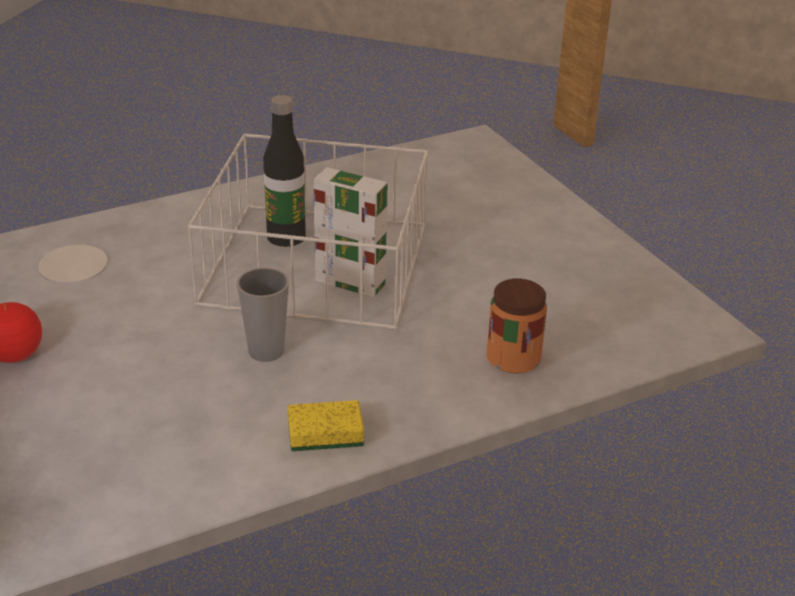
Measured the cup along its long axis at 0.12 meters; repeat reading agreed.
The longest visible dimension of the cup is 0.12 meters.
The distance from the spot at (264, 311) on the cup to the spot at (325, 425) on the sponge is 0.17 meters.
